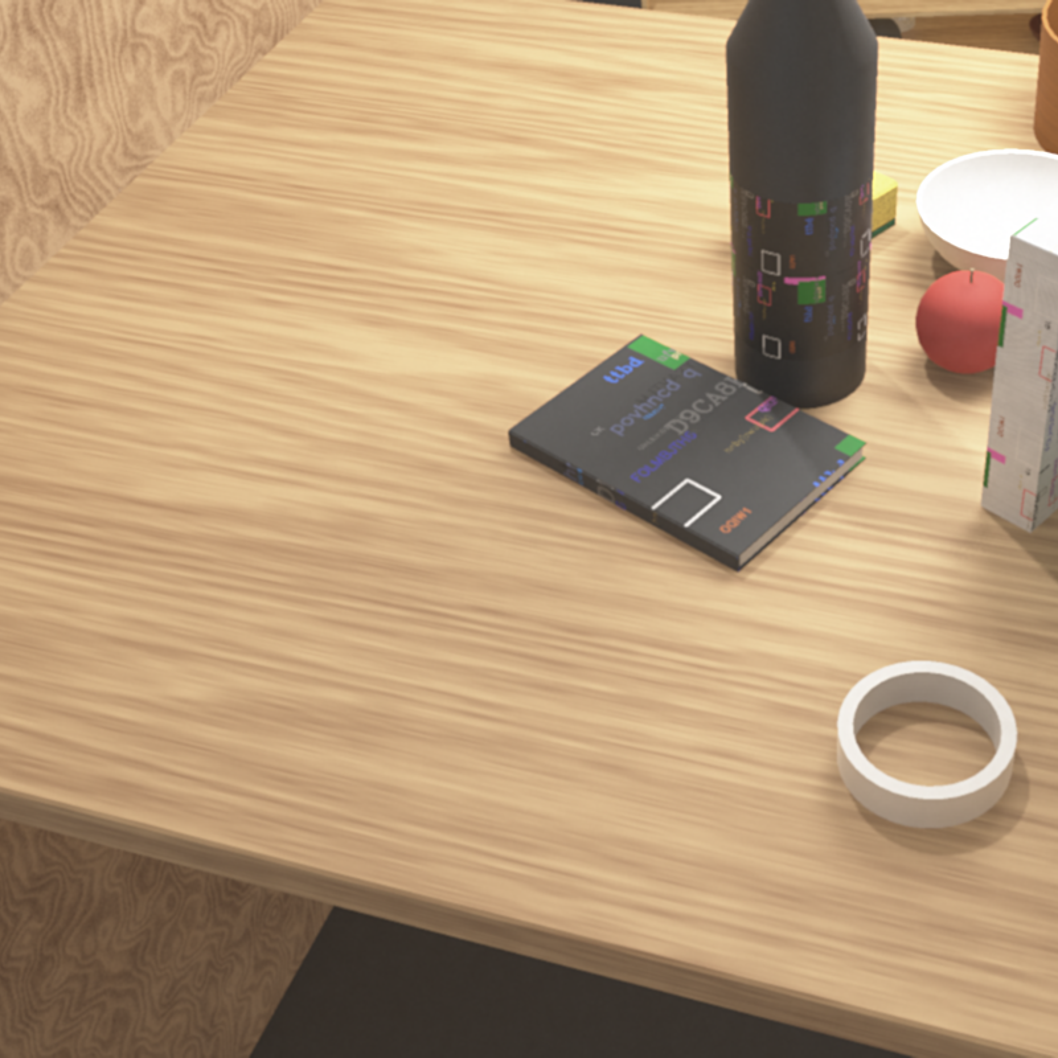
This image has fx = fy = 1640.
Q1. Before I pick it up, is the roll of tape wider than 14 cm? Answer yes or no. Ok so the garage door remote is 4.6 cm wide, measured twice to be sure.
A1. No.

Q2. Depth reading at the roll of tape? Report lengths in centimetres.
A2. 81

